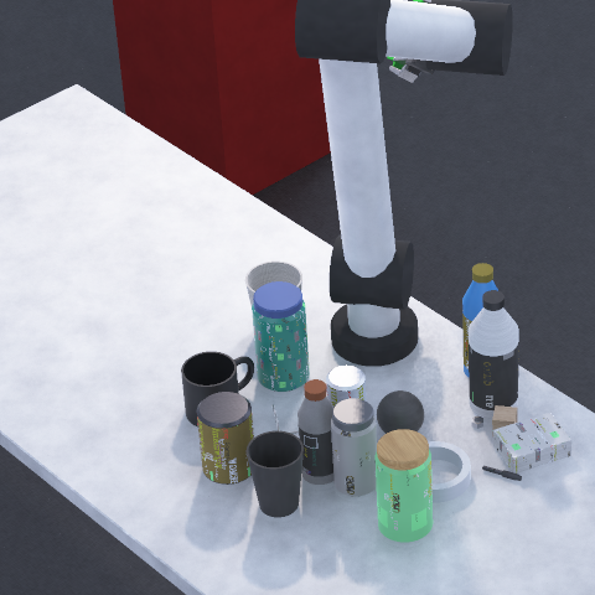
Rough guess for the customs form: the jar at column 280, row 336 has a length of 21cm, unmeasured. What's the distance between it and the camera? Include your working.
Actual size ≈ 15.9 cm
Edge pixels: (276, 281), (283, 390)
Size in the image = √((283 − 276)² + (390 − 281)²) = 109 px
Focal length ≈ 2420 px
Distance = focal length × actual size ÷ size in the image = 2420 × 15.9 ÷ 109 = 353.0 cm
